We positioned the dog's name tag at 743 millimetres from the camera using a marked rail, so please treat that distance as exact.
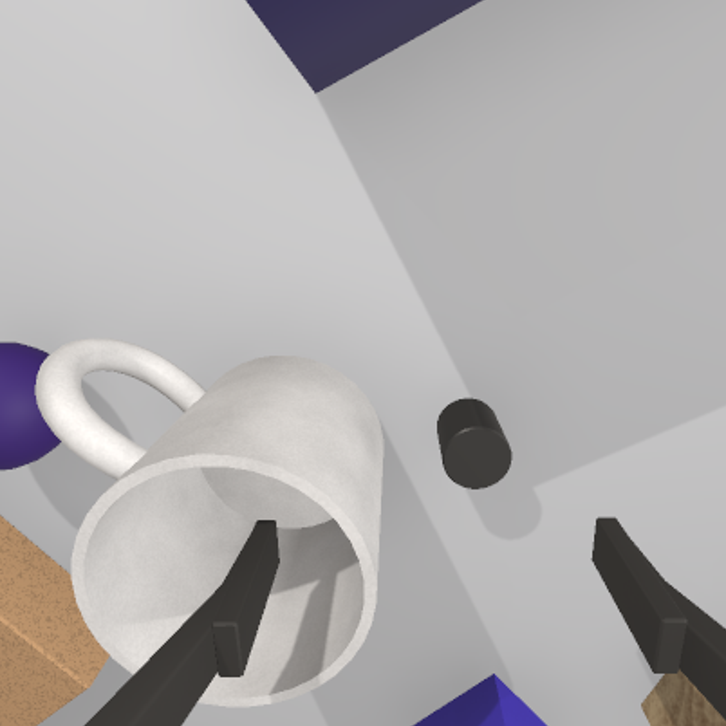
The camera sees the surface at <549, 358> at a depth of 184 millimetres.
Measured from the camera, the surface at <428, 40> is 155 millimetres away.
